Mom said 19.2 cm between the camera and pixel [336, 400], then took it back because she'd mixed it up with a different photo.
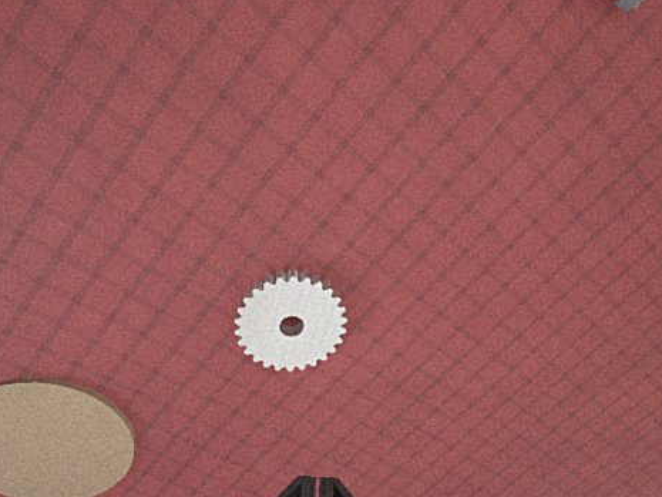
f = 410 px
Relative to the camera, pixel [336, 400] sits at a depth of 24.2 cm.
